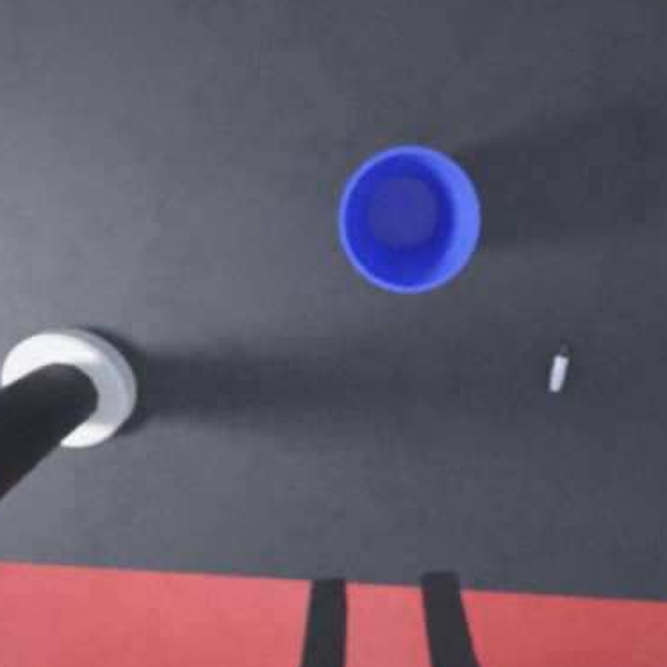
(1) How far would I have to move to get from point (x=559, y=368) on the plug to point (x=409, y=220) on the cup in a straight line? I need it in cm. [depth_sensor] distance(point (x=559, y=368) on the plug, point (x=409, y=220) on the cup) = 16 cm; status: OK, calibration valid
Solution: 16
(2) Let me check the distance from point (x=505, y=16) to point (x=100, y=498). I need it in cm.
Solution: 47.3
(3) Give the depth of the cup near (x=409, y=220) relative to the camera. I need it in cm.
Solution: 37.1
